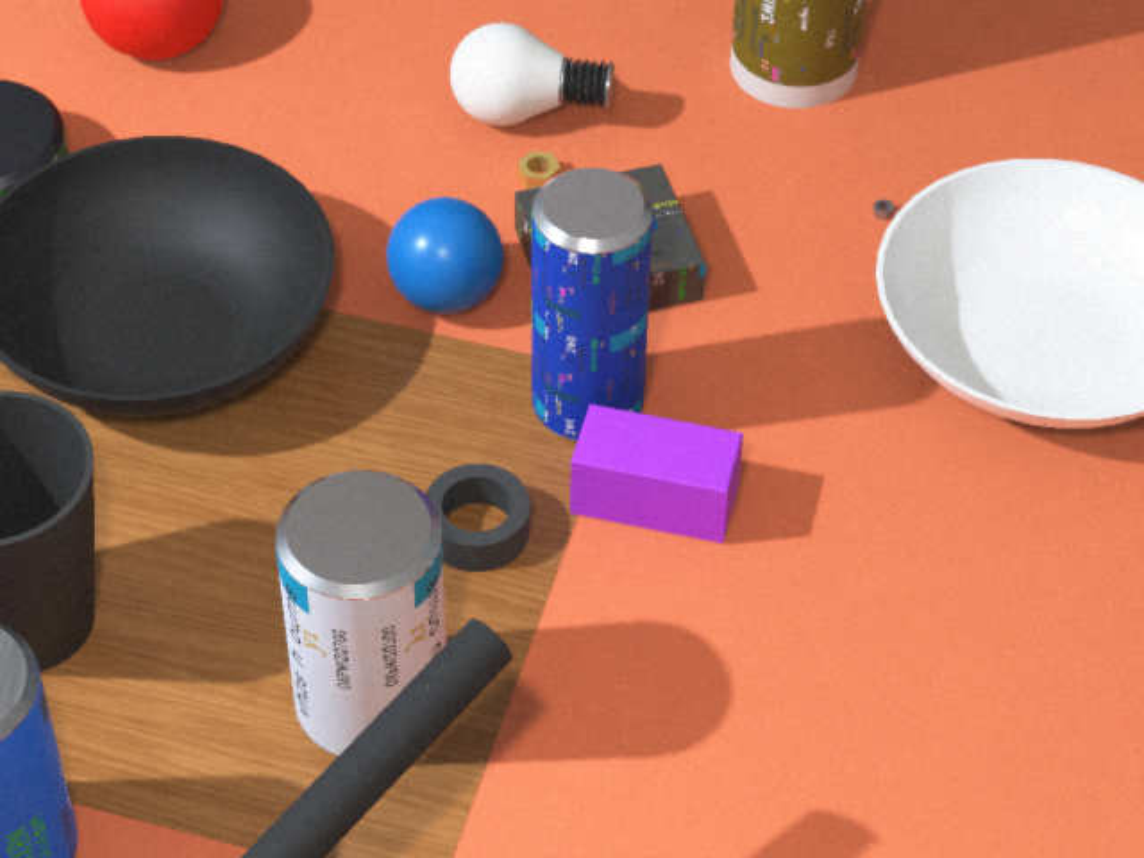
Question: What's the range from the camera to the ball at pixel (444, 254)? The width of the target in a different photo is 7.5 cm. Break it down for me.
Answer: Real span ≈ 5.6 cm
Edge pixels: (389, 273), (499, 237)
Span in the image = sqrt((499 - 389)^2 + (273 - 237)^2) = 116 px
Focal length ≈ 2630 px
Depth = focal length * real span / span in the image = 2630 * 5.6 / 116 = 127.0 cm
